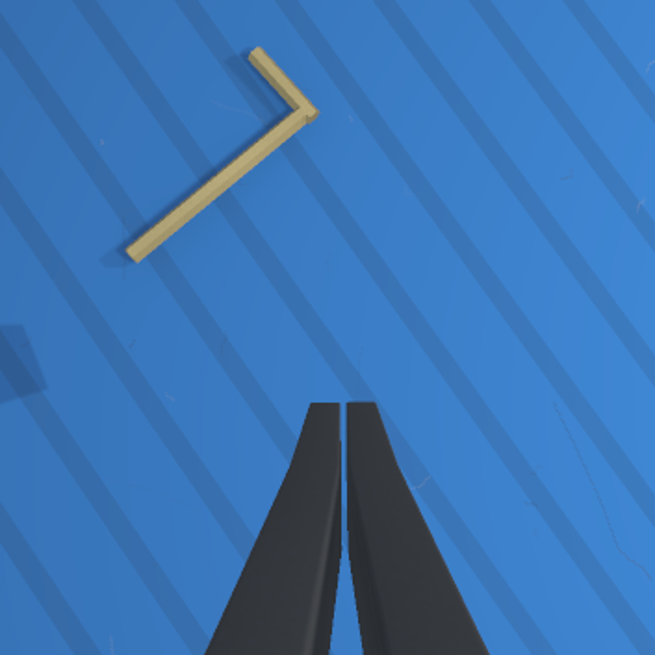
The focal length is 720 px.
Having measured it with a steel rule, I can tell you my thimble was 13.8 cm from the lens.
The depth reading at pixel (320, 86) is 22.2 cm.
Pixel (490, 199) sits 22 cm from the camera.
